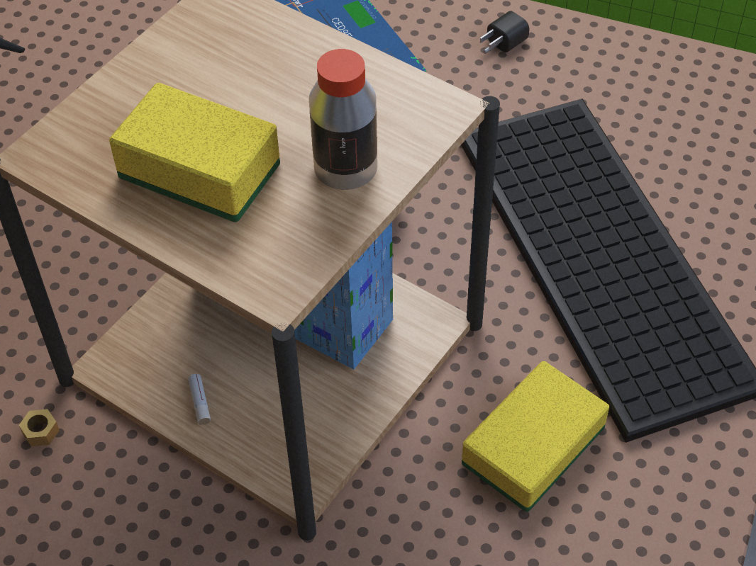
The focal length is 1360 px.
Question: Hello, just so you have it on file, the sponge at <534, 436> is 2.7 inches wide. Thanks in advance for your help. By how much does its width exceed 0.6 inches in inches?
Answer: 2.1 inches

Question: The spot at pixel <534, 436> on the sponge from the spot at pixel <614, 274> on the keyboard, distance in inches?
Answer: About 7.1 inches

